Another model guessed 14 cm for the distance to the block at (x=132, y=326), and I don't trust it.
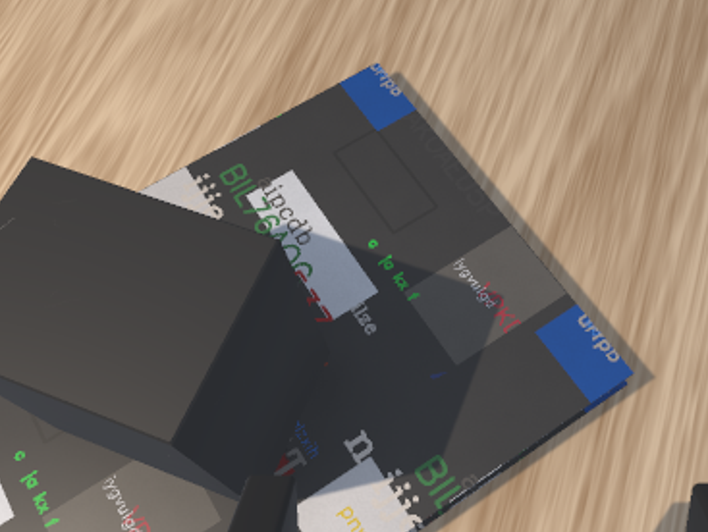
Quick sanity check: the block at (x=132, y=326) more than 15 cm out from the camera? yes
